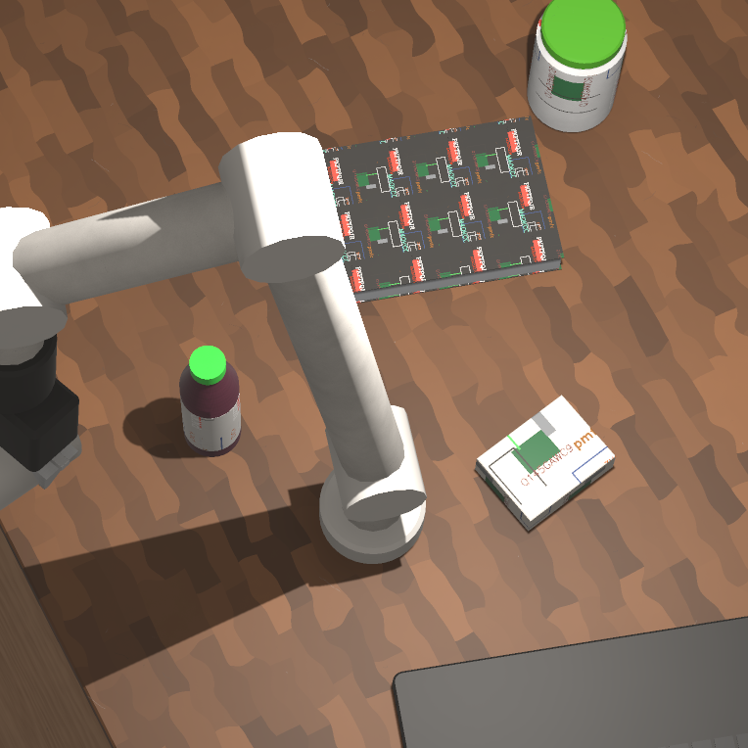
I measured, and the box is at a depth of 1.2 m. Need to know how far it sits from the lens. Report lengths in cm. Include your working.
Distance: about 120.0 cm (from the question)
So the depth is 120.0 cm.
